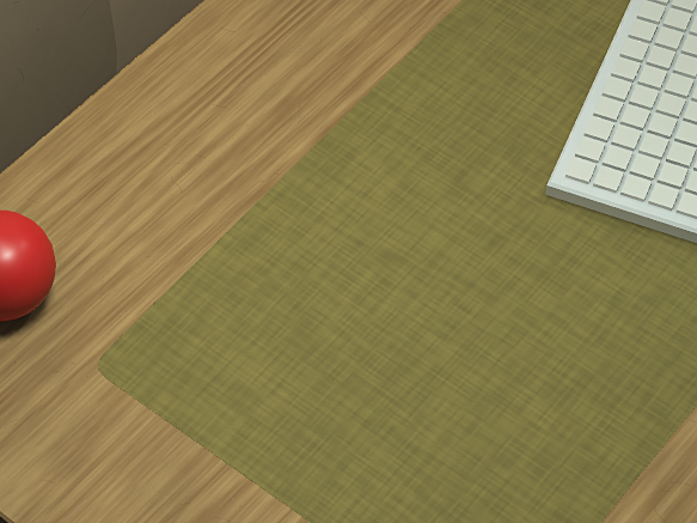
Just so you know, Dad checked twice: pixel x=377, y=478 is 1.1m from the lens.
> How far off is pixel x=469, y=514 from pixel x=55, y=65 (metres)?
approx. 0.53m
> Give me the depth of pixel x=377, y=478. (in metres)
1.1m
